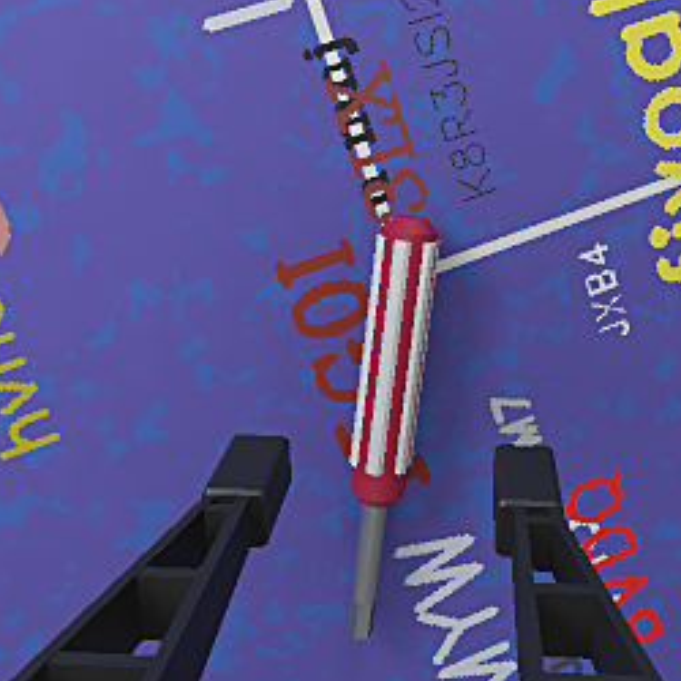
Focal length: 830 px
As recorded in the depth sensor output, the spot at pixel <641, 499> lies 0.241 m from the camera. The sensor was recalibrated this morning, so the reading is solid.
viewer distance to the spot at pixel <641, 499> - 0.241 m
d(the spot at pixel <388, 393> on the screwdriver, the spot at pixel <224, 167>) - 0.068 m
